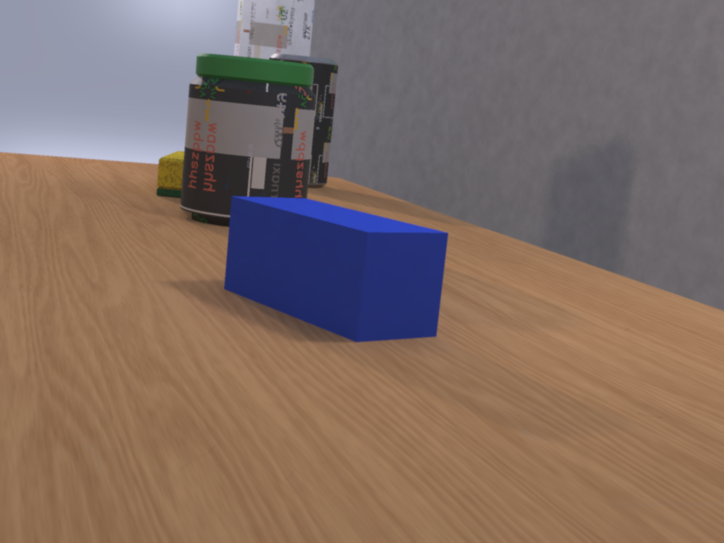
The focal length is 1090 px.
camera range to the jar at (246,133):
68cm
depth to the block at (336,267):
41.7cm
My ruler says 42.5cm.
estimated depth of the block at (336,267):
42.5cm
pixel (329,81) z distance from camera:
103.8cm
